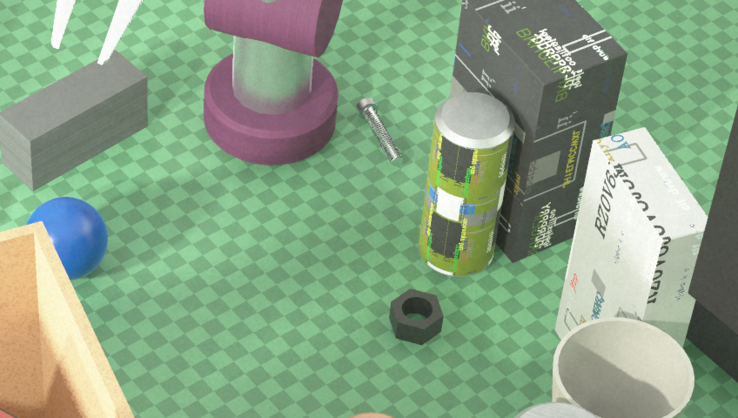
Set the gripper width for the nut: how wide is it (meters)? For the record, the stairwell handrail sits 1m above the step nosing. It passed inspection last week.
0.04
